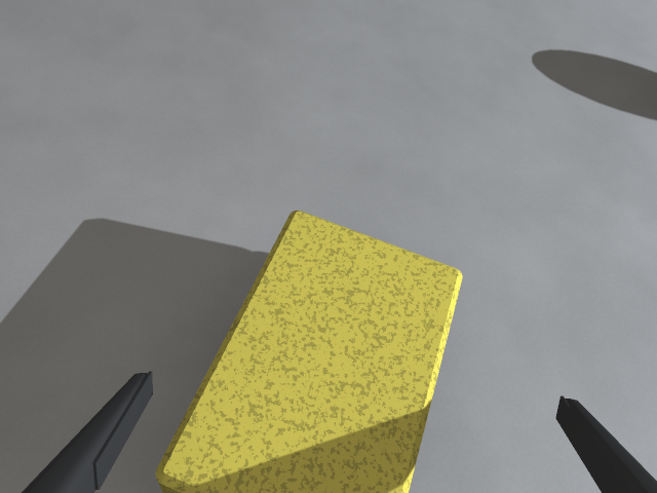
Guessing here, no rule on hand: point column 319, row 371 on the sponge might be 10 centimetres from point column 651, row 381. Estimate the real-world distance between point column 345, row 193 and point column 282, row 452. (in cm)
11.6 centimetres
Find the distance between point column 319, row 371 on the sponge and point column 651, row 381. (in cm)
12.5 centimetres
